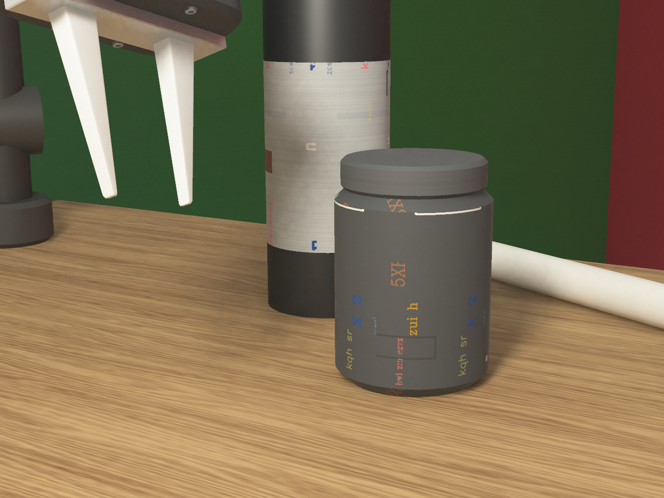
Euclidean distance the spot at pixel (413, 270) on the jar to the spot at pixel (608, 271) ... 199 millimeters.
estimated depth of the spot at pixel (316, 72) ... 578 millimeters.
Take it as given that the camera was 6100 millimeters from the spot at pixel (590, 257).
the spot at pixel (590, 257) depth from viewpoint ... 6100 millimeters.
